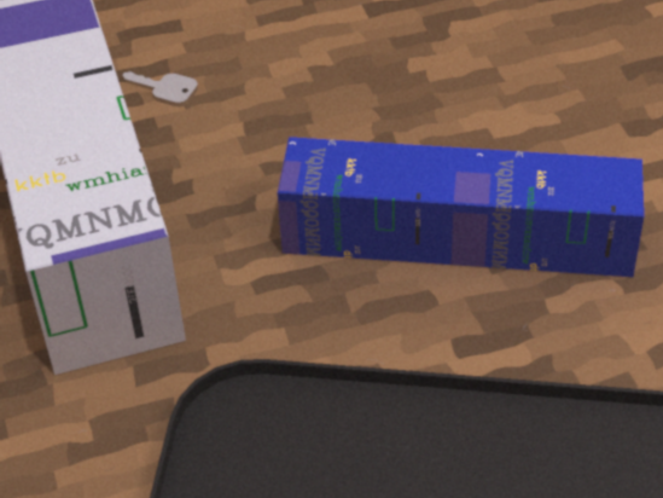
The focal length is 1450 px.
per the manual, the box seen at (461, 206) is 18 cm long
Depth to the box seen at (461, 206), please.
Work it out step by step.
Physical size ≈ 18.0 cm (your figure)
Edges: (277, 195), (643, 218)
Size in pixels = √((643 − 277)² + (218 − 195)²) = 367 px
Distance from the camera = focal length × physical size / size in pixels = 1450 × 18.0 / 367 = 71.1 cm
